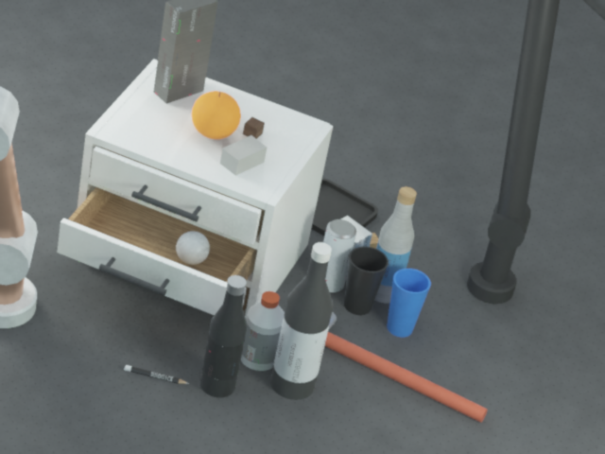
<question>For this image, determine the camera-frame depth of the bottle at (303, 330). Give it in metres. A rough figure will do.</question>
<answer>3.2m.</answer>
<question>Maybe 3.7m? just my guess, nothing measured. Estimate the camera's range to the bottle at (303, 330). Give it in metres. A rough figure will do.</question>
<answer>3.2m.</answer>
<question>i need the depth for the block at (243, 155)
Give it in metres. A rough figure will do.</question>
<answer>3.3m.</answer>
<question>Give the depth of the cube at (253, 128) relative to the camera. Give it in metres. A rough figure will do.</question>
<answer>3.3m.</answer>
